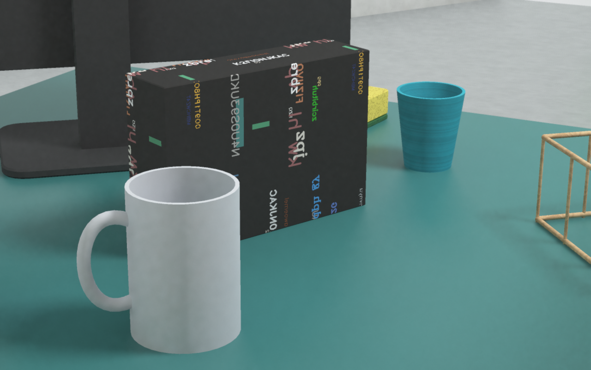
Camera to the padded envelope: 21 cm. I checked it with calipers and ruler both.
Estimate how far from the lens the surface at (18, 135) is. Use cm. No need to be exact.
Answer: 132 cm or so.
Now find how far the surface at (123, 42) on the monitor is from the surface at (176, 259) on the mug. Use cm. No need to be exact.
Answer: 46 cm or so.
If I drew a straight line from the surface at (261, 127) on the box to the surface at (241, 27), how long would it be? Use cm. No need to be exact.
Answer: 29 cm or so.
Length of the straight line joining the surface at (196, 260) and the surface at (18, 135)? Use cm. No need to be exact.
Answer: About 54 cm, straight-line.
